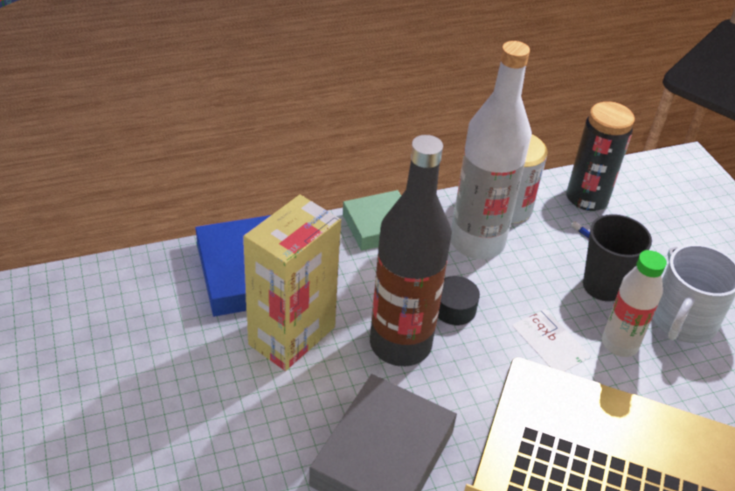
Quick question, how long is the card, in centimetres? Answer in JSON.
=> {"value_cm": 8.3}
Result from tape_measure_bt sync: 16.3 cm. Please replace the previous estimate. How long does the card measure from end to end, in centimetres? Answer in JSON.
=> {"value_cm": 16.3}
